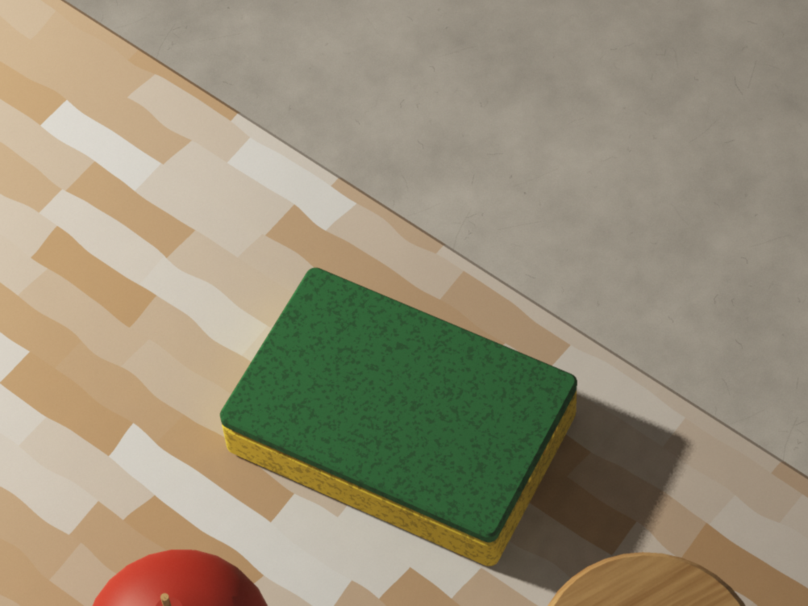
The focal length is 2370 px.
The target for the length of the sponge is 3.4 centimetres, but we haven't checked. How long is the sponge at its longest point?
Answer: Approximately 10.9 centimetres.
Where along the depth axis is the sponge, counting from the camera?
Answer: Approximately 81.7 centimetres.
